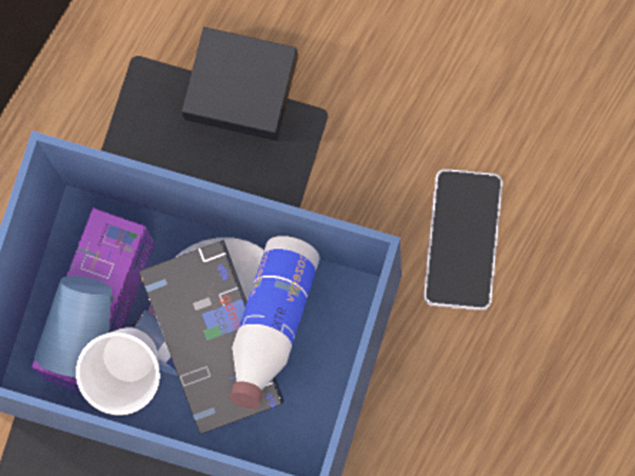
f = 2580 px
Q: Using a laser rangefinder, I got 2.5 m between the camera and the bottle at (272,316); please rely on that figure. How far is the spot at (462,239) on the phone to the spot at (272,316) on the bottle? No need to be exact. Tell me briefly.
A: 0.3 m
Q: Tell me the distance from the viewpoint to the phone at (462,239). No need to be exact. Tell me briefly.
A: 2.7 m.
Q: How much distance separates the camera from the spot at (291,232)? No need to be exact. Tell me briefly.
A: Depth: 2.6 m.
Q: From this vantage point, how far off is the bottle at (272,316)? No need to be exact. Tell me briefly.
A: The answer is 2.5 m.
